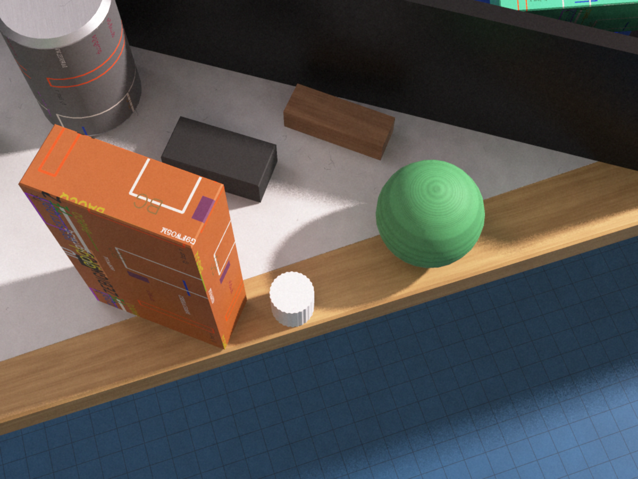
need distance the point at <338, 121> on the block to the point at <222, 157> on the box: approximately 8.6 cm
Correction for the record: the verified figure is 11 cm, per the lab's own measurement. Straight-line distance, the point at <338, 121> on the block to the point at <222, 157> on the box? 11 cm
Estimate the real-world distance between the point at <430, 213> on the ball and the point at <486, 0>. approximately 24.8 cm
